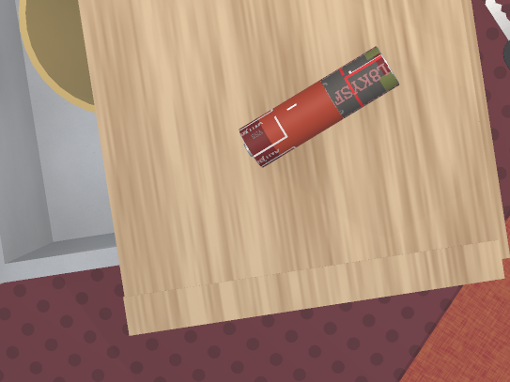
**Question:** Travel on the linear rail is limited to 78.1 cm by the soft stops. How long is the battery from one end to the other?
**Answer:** approx. 6.6 cm

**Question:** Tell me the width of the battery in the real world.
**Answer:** approx. 1.8 cm

